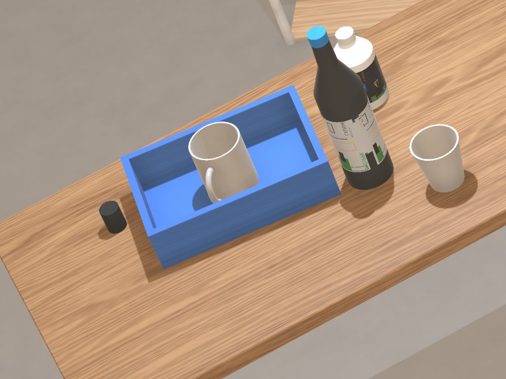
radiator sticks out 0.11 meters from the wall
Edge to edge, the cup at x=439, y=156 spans 0.07 meters.
